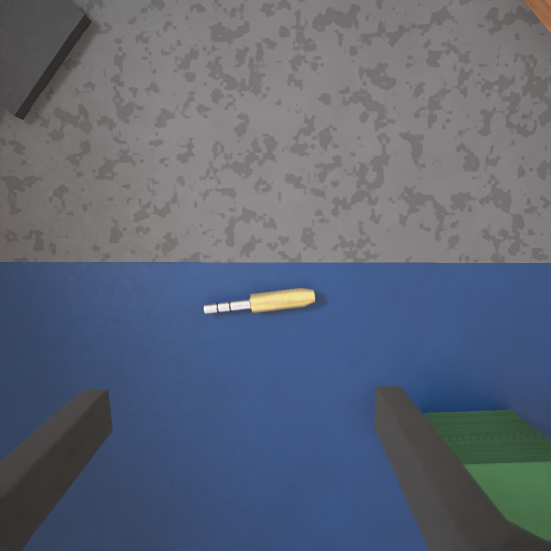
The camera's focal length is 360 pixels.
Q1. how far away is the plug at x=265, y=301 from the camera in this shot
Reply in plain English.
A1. The camera depth at the plug at x=265, y=301 is 21.7 centimetres.

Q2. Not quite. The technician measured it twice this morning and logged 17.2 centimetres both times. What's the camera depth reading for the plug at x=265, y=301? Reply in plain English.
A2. The distance between the lens and the plug at x=265, y=301 is 17.2 centimetres.

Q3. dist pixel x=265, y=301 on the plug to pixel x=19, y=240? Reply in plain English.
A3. The direct distance between pixel x=265, y=301 on the plug and pixel x=19, y=240 works out to 12.5 centimetres.

